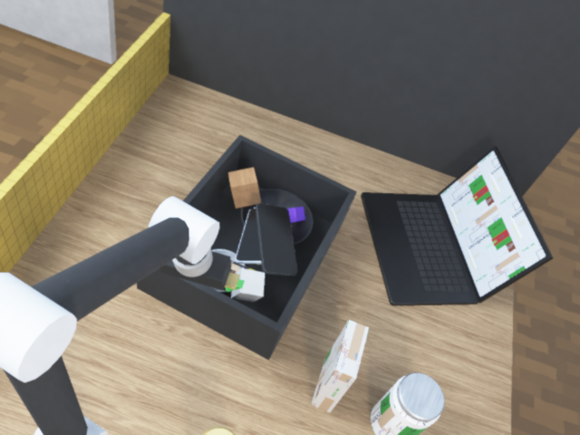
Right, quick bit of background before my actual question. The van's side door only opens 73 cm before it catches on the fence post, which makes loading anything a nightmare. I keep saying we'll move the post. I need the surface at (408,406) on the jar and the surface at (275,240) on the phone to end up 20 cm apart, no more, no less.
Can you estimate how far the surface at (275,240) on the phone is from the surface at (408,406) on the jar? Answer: 40.2 cm
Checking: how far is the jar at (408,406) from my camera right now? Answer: 87.7 cm
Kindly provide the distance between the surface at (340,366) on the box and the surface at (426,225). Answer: 56.6 cm
